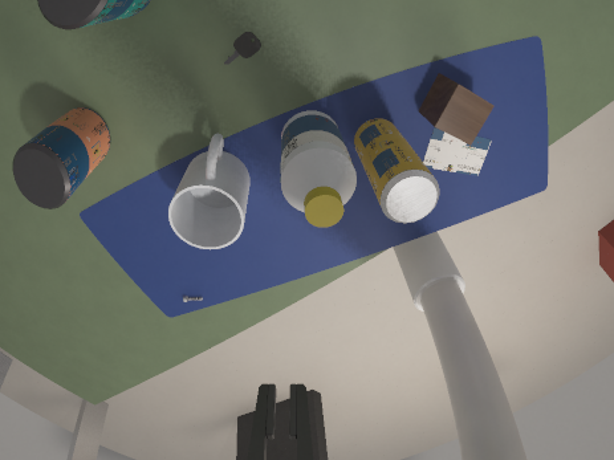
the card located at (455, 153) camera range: 406 millimetres
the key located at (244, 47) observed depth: 319 millimetres
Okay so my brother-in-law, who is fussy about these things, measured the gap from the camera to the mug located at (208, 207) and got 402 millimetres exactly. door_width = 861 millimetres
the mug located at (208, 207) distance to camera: 402 millimetres
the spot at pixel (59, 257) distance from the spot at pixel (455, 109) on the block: 557 millimetres
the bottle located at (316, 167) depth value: 264 millimetres
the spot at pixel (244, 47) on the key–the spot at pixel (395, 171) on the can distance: 186 millimetres
